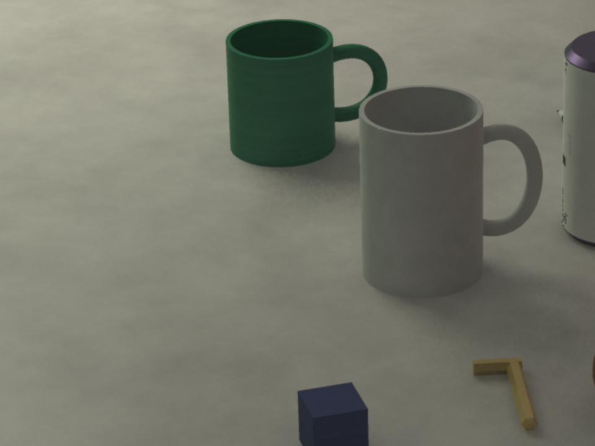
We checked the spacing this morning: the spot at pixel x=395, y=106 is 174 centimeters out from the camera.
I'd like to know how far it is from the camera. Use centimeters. Using the given value, 174 centimeters.
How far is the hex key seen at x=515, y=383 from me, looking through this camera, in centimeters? The depth is 160 centimeters.
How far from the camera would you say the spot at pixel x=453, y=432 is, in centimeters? It's 157 centimeters away.
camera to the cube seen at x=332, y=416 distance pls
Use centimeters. The depth is 153 centimeters.
